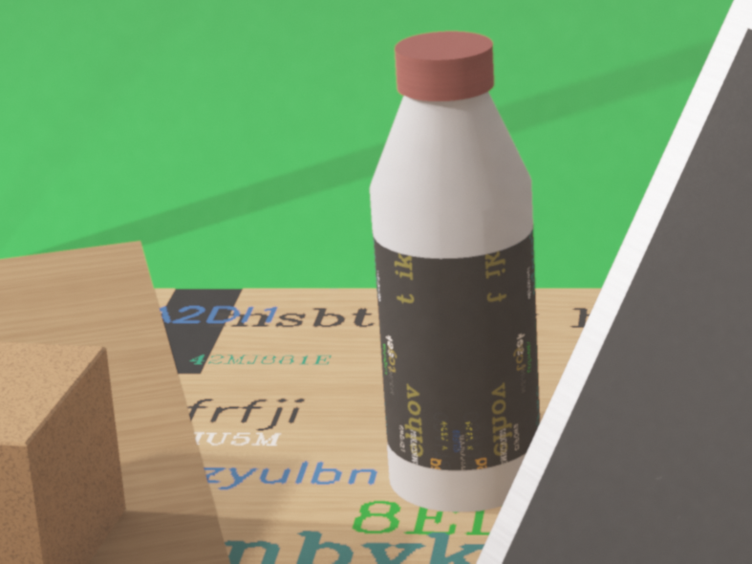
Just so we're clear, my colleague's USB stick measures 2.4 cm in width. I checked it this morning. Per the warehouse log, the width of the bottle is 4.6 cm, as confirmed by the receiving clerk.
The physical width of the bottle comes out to 4.6 cm.
